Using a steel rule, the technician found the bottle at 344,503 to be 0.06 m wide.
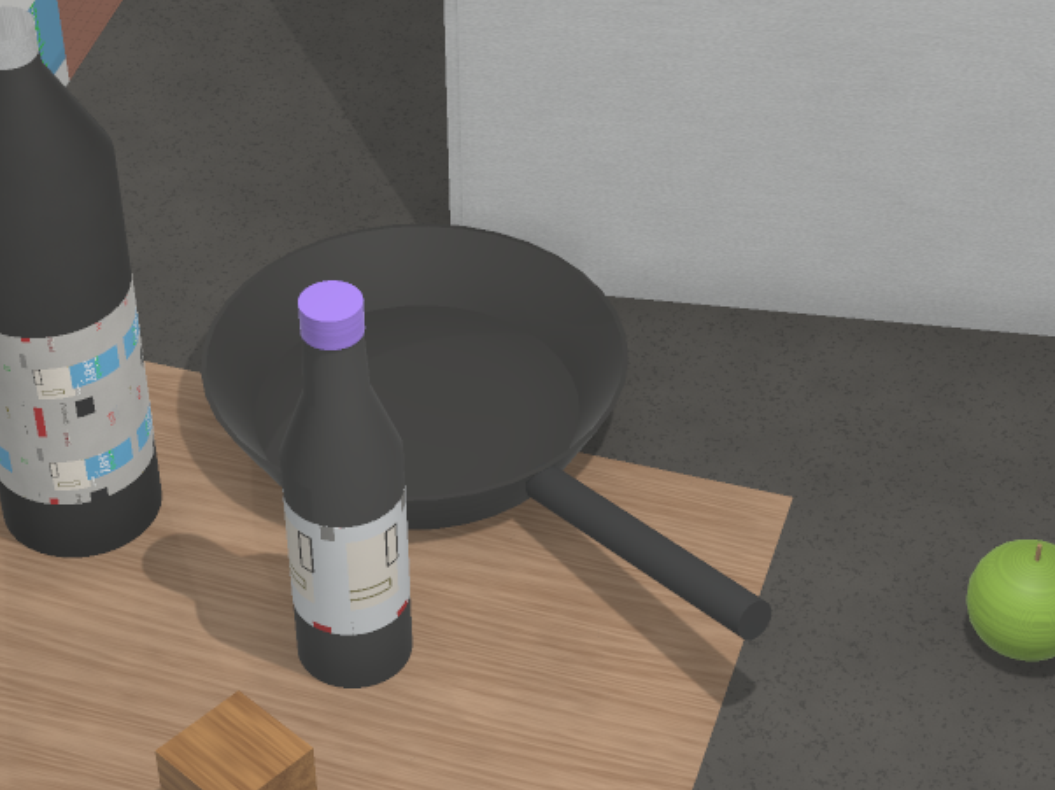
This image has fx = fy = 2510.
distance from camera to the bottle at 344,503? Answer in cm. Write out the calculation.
Real span = 6.0 cm (as stated)
Edges: (282, 489), (404, 479)
Span in pixels = √((404 − 282)² + (489 − 479)²) = 122 px
Distance from the camera = focal length × real span / span in pixels = 2510 × 6.0 / 122 = 123.4 cm
